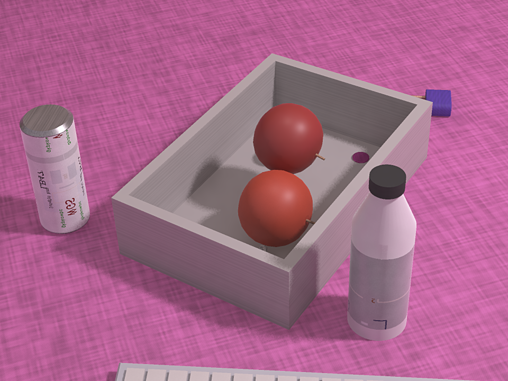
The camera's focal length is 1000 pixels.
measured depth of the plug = 116 cm
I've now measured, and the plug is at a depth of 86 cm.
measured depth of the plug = 86 cm
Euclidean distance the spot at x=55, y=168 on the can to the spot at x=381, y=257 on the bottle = 25 cm
